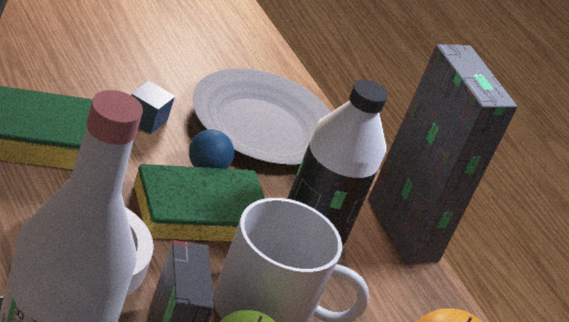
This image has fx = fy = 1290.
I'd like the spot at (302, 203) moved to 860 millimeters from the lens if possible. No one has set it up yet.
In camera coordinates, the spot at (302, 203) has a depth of 1131 millimeters.
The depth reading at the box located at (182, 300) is 961 millimeters.
